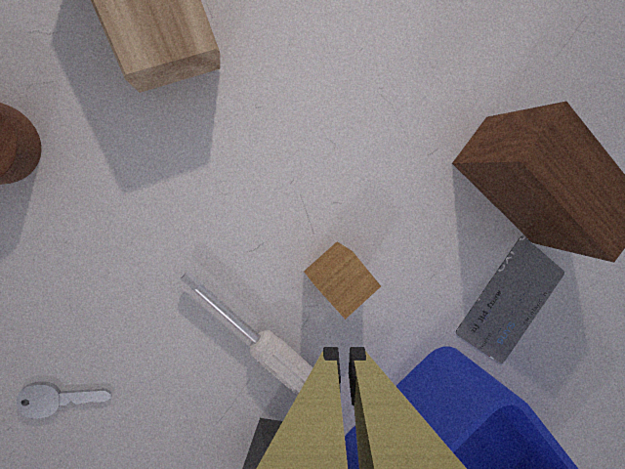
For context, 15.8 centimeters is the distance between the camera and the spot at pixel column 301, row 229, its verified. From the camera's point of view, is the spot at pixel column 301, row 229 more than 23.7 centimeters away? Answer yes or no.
No

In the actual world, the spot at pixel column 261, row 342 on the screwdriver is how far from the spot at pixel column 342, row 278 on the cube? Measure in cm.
4.5

